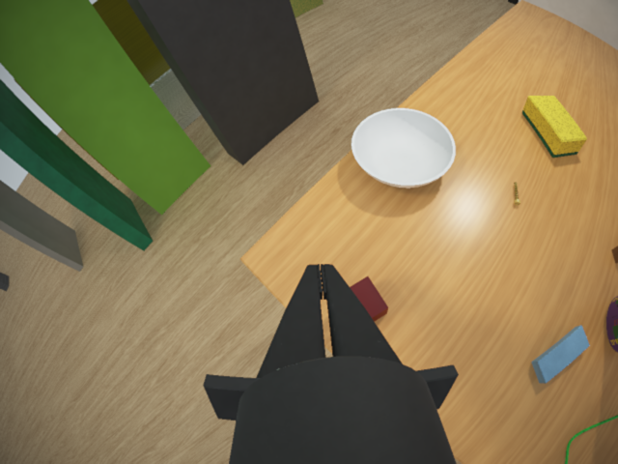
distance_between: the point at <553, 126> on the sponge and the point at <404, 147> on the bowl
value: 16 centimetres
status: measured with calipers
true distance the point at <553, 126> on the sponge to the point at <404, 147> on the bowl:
16 centimetres
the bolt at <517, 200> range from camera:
18.8 centimetres
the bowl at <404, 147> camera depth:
23.8 centimetres
